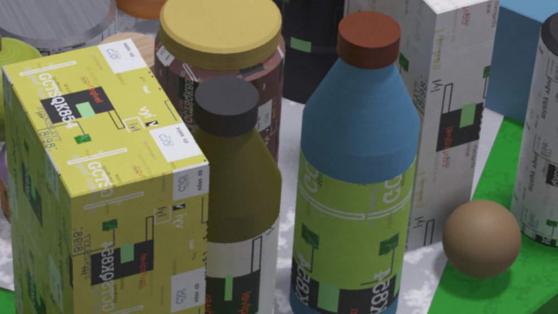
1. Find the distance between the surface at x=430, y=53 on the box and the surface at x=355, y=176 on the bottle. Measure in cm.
About 8.4 centimetres.
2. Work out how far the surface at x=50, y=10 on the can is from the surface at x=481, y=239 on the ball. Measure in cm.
31.8 centimetres
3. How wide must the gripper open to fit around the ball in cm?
About 4.2 centimetres across.
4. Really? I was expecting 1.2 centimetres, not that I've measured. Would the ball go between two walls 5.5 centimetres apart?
Yep
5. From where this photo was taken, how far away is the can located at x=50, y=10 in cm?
Around 112.8 centimetres.
